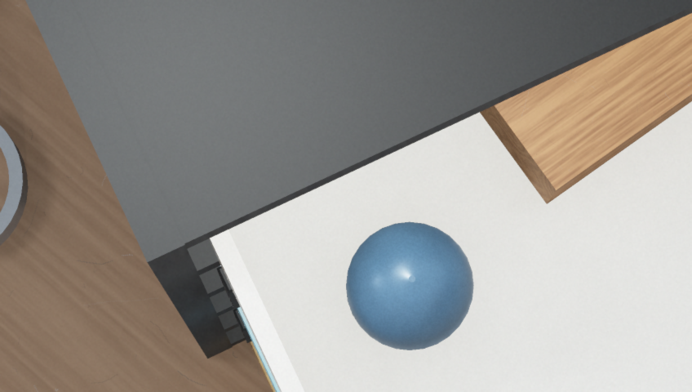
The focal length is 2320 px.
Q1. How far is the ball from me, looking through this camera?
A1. Roughly 0.914 m.

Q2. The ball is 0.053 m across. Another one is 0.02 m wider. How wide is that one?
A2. That would be 0.073 m.

